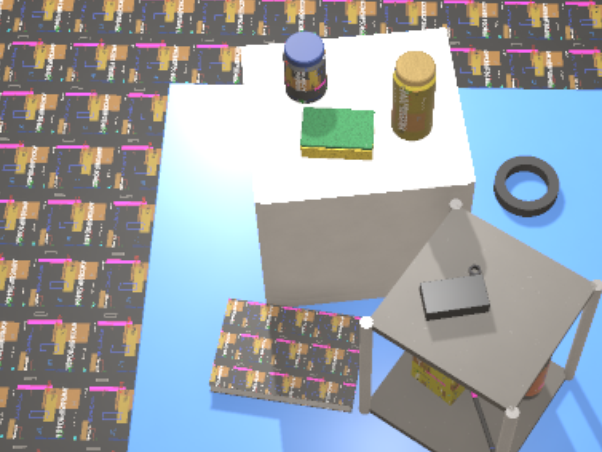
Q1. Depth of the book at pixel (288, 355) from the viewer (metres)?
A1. about 2.19 meters

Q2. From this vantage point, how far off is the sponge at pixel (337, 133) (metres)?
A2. about 2 meters

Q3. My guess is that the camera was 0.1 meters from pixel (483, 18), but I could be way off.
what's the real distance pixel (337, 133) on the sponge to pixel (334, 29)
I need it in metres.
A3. about 1.51 meters

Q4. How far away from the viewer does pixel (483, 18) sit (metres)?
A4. about 3.46 meters

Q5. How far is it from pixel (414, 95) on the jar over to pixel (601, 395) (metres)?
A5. about 0.61 meters

